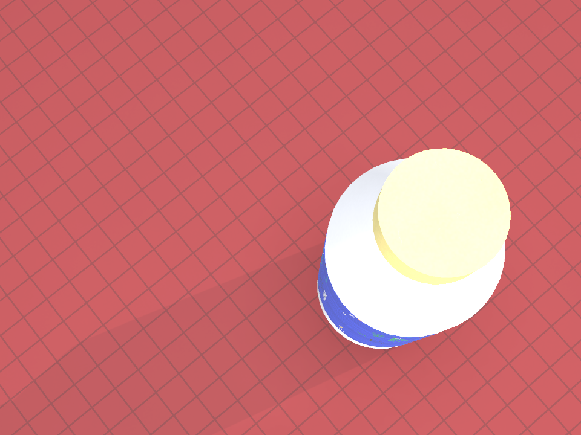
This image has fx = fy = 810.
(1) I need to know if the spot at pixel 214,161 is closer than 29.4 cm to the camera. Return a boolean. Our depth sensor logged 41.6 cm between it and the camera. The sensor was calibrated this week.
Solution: False.
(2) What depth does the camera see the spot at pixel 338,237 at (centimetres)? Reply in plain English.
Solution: It's 27.3 cm away.
